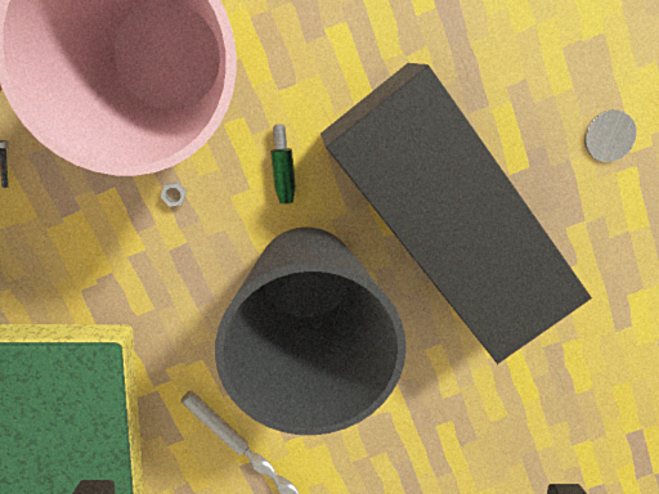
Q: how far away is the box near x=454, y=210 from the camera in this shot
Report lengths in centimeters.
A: 24 centimetres
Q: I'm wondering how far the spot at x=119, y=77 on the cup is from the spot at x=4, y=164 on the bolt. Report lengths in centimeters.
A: 6.4 centimetres
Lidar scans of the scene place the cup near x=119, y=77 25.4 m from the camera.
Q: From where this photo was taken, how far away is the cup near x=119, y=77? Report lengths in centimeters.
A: It looks closer to 25.4 centimetres, so I'd double-check that 25.4 m.
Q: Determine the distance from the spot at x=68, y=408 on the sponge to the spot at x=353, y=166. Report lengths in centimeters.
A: 16.9 centimetres
